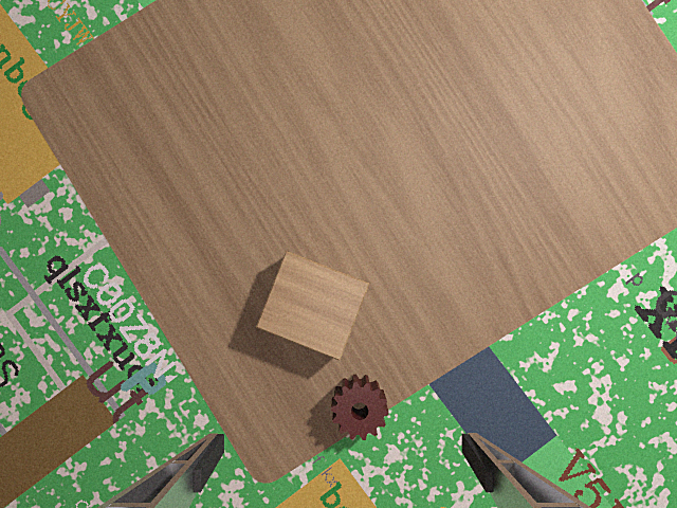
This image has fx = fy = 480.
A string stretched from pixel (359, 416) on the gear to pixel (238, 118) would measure 19 cm.
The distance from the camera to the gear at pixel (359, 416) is 27.1 cm.
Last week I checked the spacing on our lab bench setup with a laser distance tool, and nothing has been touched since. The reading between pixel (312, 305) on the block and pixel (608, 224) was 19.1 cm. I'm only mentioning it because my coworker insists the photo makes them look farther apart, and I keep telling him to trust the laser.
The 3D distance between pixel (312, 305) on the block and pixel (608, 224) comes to 19.1 cm.
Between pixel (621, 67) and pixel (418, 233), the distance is 16.5 cm.
